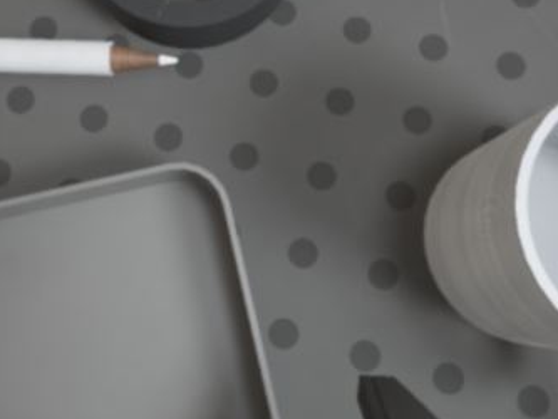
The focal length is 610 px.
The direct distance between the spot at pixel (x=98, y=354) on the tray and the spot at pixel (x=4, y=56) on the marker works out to 13.5 cm.
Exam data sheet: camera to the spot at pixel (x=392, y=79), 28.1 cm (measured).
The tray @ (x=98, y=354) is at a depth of 25.1 cm.
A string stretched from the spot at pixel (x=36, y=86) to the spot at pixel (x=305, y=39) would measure 12.5 cm.
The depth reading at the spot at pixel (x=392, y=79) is 28.1 cm.
